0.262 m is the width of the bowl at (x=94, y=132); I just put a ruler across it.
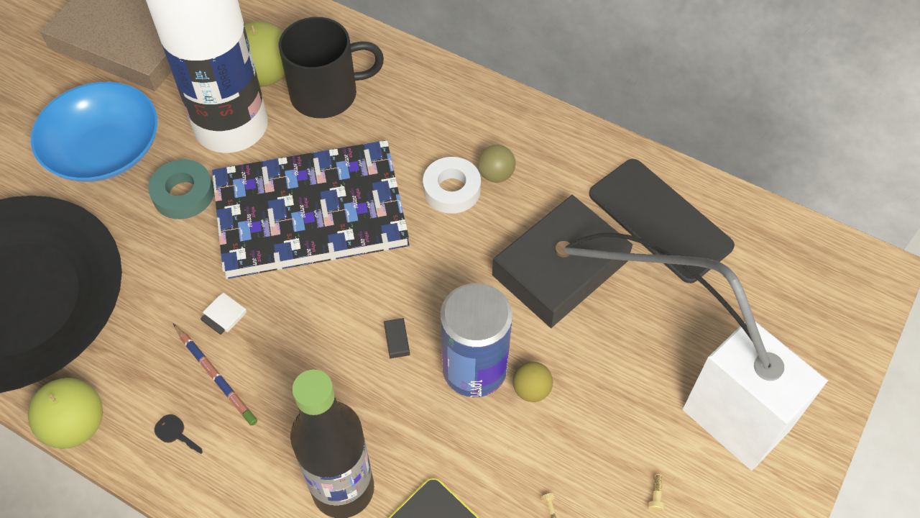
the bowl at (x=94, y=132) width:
0.262 m
